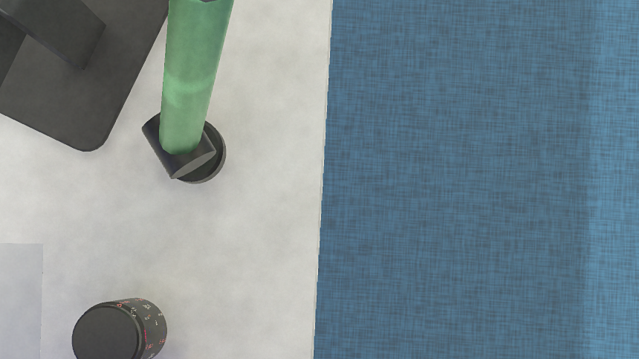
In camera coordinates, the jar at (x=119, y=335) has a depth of 94 cm.
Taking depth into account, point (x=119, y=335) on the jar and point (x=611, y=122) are 114 cm apart.
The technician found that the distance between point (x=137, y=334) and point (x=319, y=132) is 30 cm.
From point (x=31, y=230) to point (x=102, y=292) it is 10 cm.
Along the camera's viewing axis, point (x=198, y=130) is 89 cm out.
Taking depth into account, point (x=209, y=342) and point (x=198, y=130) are 28 cm apart.
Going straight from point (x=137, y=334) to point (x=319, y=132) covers 30 cm.
